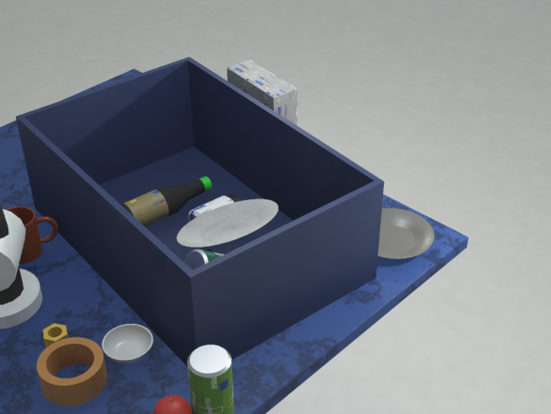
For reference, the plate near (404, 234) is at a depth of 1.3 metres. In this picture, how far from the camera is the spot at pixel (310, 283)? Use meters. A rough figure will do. 1.1 metres.
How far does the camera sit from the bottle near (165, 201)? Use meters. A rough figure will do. 1.3 metres.
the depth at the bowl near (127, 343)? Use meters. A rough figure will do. 1.1 metres.
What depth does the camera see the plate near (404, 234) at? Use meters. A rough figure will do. 1.3 metres.
